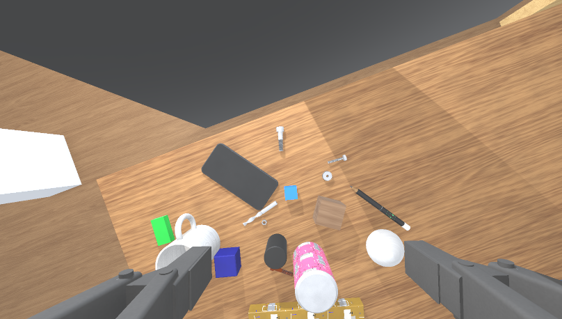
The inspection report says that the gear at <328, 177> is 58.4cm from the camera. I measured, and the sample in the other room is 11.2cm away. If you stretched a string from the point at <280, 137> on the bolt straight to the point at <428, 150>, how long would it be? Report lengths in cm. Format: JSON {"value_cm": 41.1}
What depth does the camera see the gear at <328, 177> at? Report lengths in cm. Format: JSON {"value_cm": 58.4}
